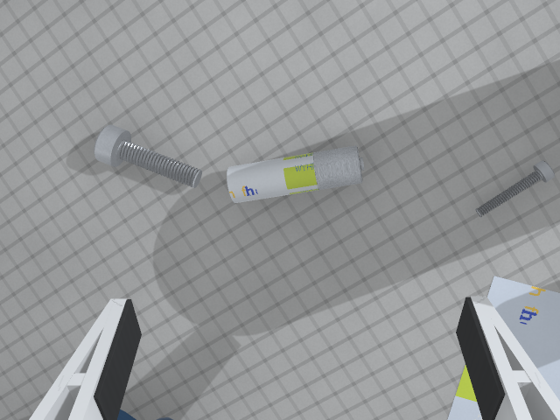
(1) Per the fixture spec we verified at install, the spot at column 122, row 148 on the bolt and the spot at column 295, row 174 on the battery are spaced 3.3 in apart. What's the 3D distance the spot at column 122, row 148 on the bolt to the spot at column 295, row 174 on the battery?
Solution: 3.3 in
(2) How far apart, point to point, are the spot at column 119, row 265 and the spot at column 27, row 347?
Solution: 2.9 in
